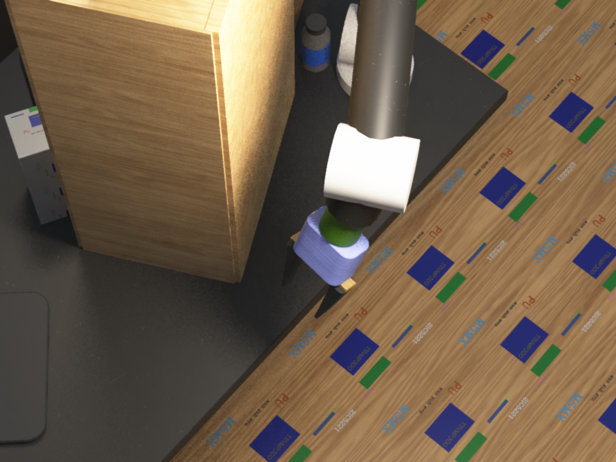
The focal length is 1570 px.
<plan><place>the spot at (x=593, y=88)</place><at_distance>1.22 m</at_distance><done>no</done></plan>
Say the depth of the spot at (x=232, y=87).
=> 1.79 m
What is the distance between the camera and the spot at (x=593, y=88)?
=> 3.07 m
